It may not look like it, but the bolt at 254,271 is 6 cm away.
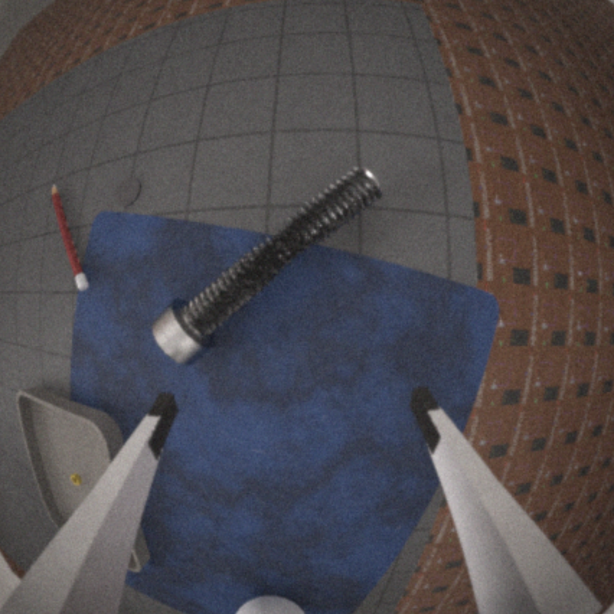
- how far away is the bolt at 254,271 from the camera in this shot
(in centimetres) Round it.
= 6
